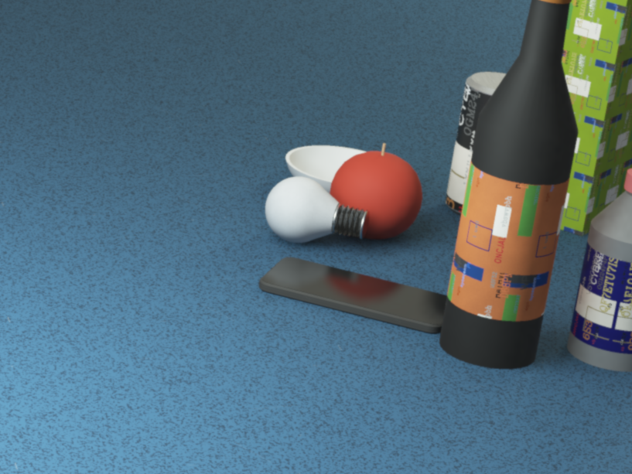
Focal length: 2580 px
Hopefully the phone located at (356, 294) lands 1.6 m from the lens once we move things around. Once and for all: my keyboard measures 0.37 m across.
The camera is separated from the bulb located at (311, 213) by 2.14 m.
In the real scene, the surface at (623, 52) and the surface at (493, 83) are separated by 0.12 m, point to point.
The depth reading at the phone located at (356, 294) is 2.06 m.
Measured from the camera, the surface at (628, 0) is 2.23 m away.
